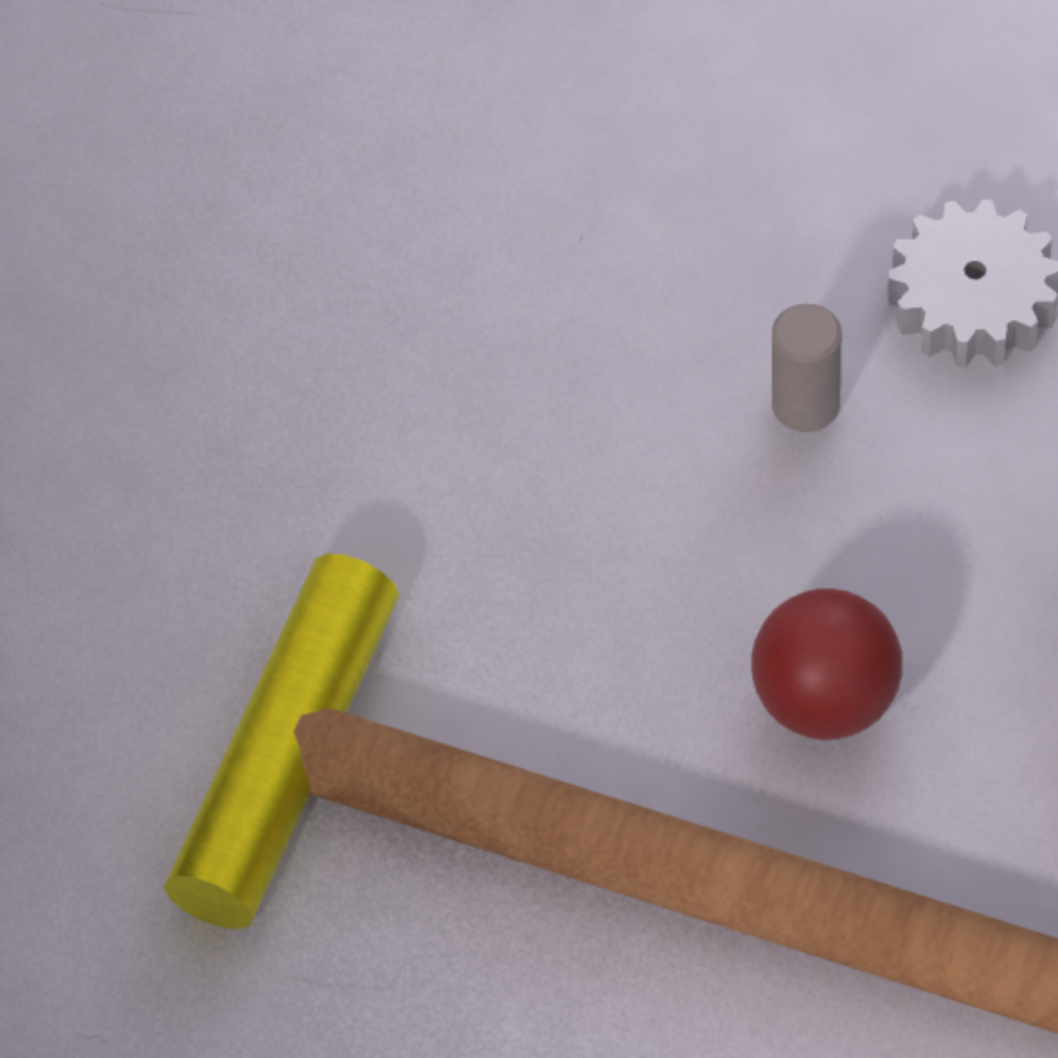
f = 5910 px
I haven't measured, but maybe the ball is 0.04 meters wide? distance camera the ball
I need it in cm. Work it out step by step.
True size ≈ 4.2 cm
Edges: (753, 663), (902, 663)
Size in the image = 902 − 753 = 149 px
Depth = focal length × true size / size in the image = 5910 × 4.2 / 149 = 166.6 cm
